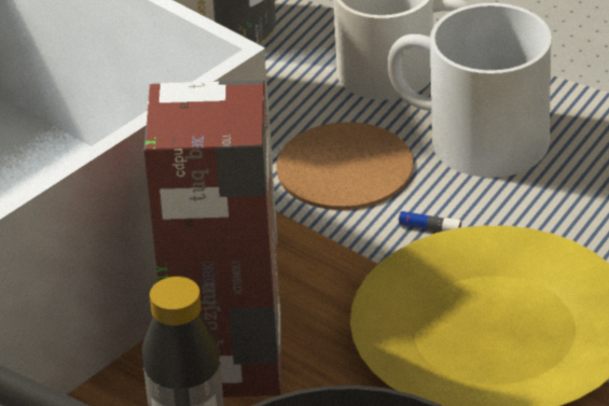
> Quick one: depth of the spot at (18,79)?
1.96 m
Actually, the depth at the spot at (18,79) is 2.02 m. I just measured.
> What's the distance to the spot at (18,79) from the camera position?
2.02 m
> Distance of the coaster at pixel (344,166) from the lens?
1.96 m
